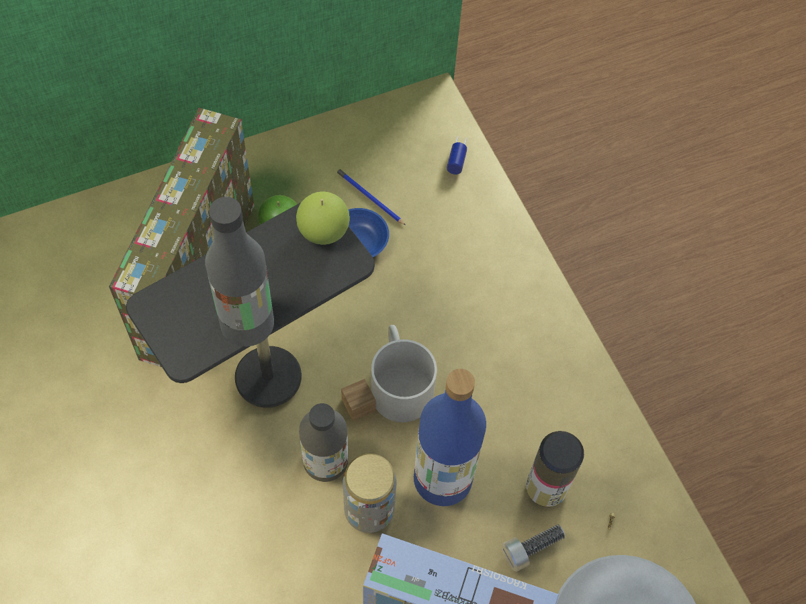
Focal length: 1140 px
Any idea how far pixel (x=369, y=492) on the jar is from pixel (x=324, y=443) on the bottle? 0.08 m
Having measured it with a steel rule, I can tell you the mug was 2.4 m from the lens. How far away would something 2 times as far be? 4.8 m
